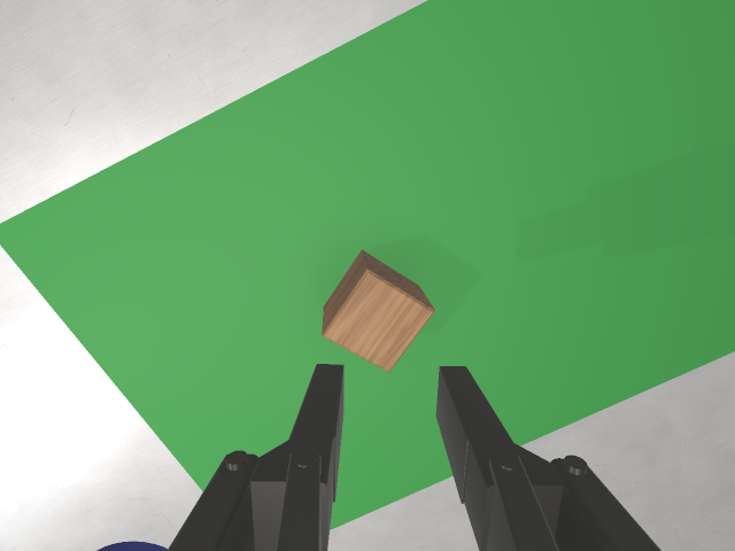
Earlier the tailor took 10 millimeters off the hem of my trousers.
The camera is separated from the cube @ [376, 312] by 217 millimeters.
